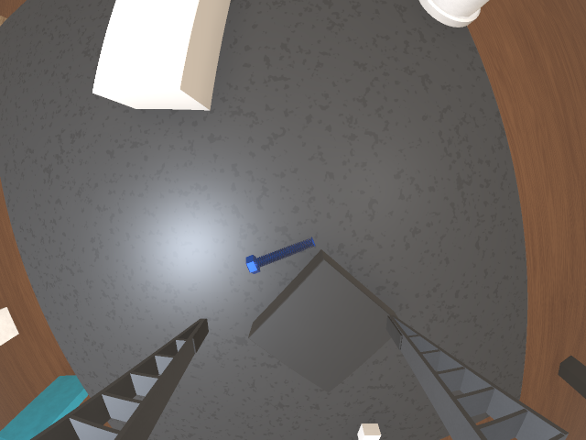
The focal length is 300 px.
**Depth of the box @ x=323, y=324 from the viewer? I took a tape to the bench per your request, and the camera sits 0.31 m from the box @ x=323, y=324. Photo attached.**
0.31 m

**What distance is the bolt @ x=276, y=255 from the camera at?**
0.329 m

